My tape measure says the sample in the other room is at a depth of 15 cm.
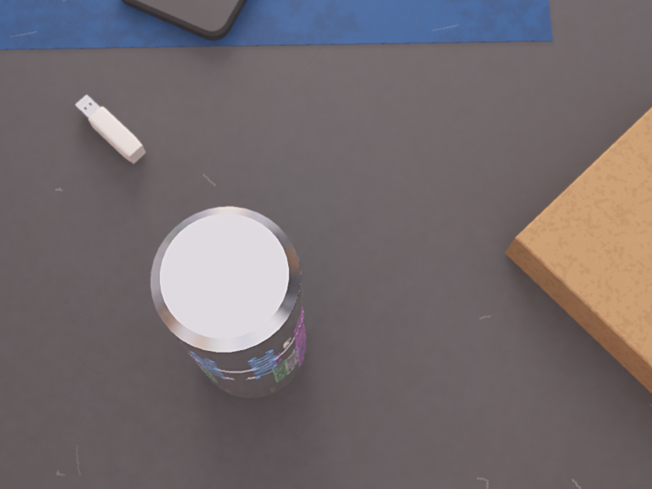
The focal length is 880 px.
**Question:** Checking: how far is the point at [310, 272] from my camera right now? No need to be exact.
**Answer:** 45 cm

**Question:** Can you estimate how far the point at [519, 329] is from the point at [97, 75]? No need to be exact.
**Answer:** 26 cm

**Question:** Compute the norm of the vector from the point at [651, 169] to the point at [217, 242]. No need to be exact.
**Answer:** 24 cm

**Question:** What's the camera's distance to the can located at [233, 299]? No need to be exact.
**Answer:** 31 cm

